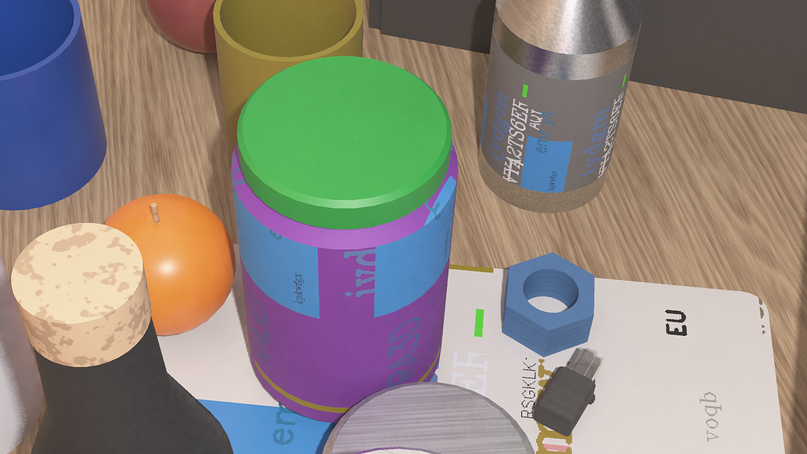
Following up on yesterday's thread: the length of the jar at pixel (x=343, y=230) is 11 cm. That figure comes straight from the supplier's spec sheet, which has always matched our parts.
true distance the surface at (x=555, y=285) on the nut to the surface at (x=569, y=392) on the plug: 4.8 cm
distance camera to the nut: 46.2 cm
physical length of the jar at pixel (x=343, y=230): 11 cm
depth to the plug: 42.9 cm
